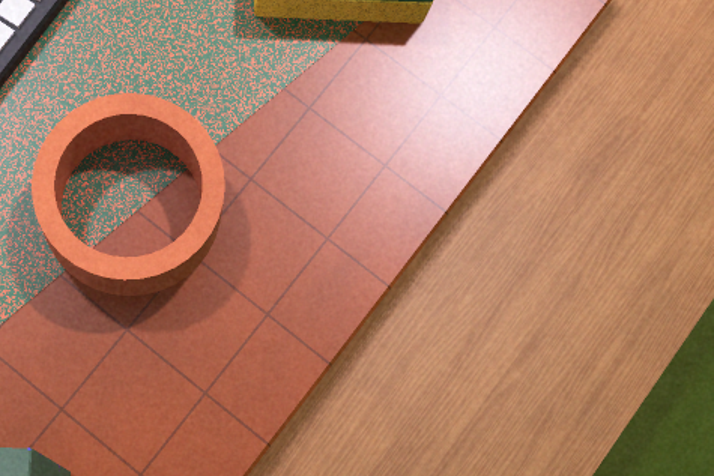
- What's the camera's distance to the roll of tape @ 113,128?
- 71.8 cm
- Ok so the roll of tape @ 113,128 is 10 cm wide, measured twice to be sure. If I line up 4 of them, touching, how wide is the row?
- 40 cm
